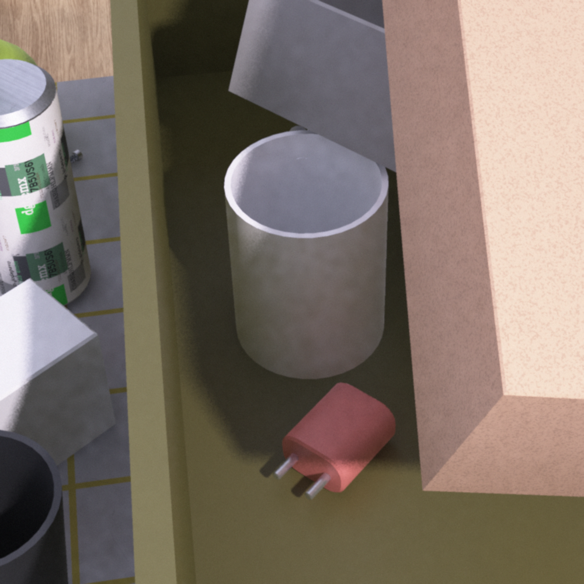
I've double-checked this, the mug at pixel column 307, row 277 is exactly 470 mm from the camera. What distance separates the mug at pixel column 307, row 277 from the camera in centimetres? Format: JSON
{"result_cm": 47}
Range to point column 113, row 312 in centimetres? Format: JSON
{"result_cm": 54}
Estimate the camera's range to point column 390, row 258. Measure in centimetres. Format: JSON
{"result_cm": 55.4}
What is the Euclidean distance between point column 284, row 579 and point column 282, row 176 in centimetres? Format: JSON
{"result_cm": 15.3}
